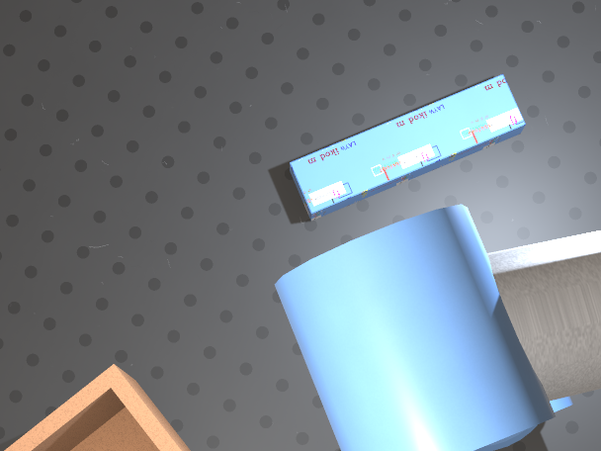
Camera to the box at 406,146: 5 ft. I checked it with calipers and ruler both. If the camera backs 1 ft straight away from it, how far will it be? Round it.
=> It works out to 6 ft.
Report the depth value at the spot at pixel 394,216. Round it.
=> The spot at pixel 394,216 has a depth from the camera of 5 ft.
